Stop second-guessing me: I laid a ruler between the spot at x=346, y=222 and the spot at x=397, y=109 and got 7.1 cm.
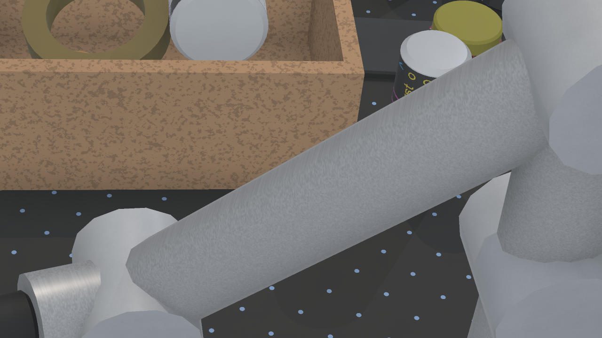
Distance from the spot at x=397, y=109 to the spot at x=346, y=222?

7.1 cm.

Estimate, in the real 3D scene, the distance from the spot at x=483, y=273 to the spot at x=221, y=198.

~16.2 cm.

